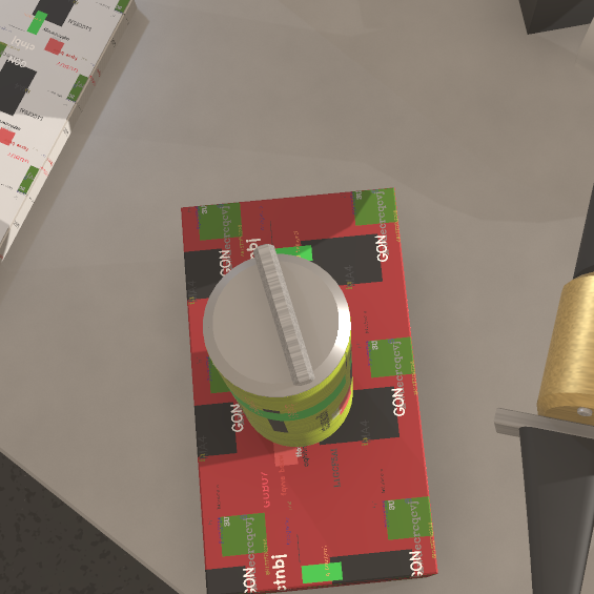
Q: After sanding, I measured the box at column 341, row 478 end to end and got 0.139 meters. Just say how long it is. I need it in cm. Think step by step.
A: Actual size = 13.9 cm, as given
There's nothing to calculate: the length is 13.9 cm.
